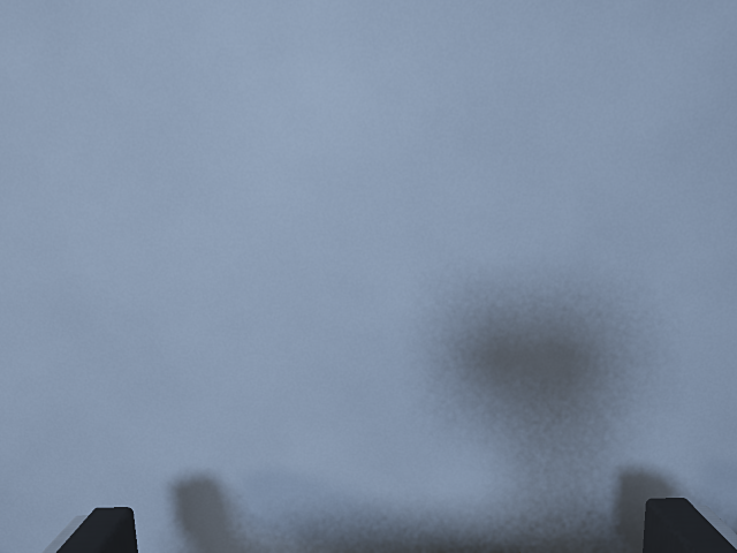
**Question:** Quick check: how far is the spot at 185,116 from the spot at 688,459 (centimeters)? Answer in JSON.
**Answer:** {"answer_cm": 15.8}

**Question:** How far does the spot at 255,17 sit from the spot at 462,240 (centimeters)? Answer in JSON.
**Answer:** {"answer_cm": 7.2}

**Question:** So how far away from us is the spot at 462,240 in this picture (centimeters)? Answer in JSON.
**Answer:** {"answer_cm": 13.2}

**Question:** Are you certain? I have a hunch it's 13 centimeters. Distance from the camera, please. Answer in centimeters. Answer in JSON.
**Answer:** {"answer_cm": 13.2}

